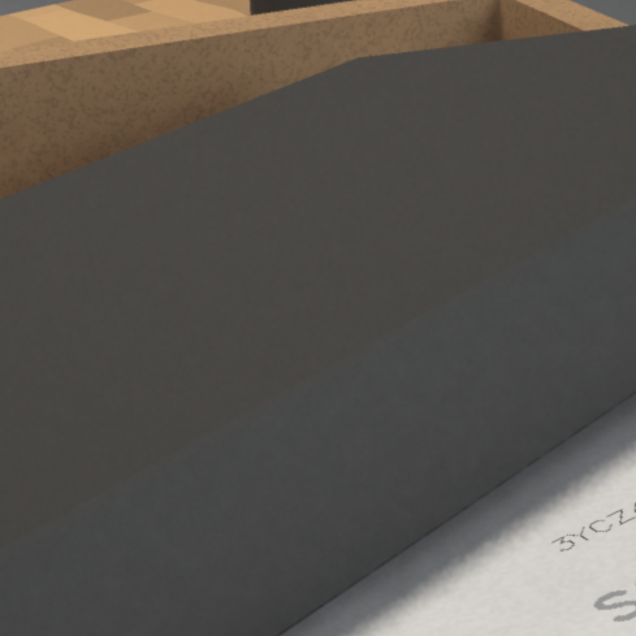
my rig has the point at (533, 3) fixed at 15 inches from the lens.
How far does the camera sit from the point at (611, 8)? roughly 139 inches
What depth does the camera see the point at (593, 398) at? roughly 6 inches
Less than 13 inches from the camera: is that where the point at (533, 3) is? no
